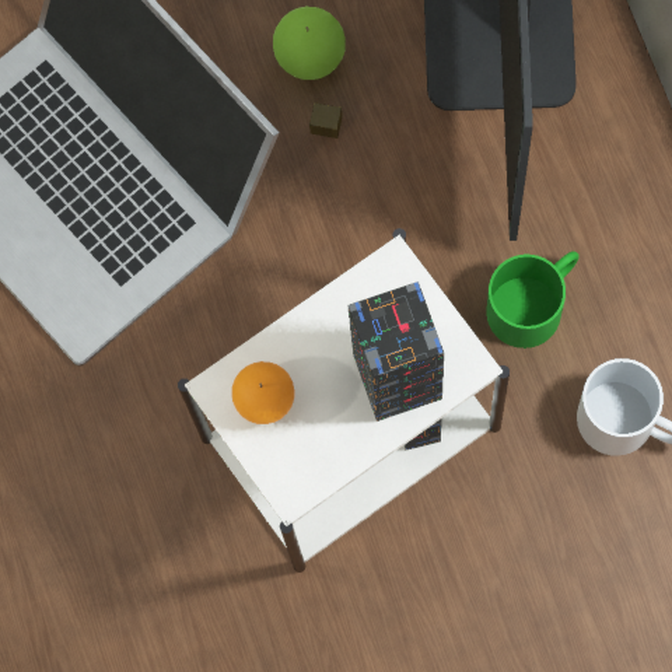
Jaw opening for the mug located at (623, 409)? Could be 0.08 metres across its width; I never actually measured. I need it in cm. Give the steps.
Depth: about 254.1 cm
Opposite edges: (581, 434), (661, 394)
Size in pixels = sqrt((661 - 581)^2 + (434 - 394)^2) = 89 px
Focal length: about 2350 px
Actual size = depth * size in pixels / focal length = 254.1 * 89 / 2350 = 9.6 cm
